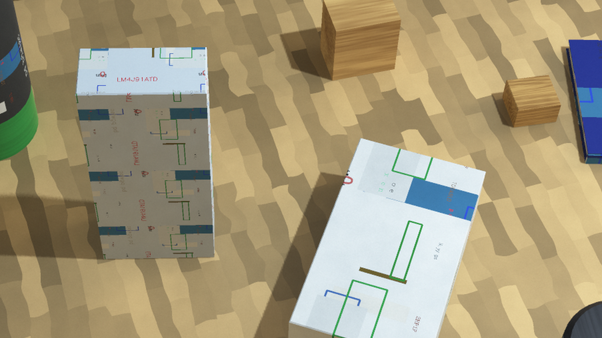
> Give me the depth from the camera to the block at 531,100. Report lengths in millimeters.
~965 mm
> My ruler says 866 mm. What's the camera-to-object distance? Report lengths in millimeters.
866 mm
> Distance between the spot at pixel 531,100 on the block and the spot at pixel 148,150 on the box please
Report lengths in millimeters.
~295 mm
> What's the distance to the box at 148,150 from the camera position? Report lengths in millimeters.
~710 mm
